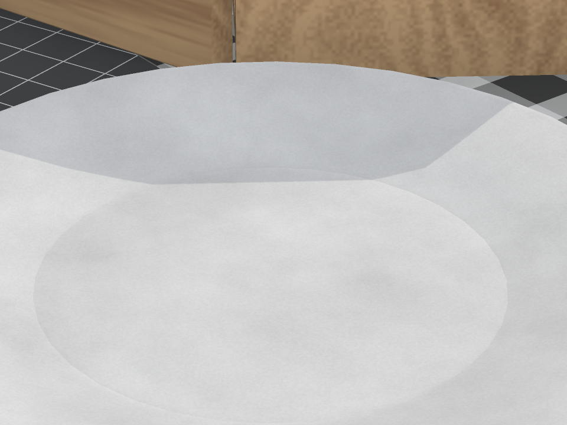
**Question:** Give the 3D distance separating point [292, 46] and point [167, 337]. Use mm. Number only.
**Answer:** 200

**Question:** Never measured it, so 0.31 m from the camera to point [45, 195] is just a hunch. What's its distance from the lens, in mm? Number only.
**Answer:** 529

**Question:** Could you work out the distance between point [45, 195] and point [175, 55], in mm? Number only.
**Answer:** 127

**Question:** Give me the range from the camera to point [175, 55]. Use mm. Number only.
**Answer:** 635

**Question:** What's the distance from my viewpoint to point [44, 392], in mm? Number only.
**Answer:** 428

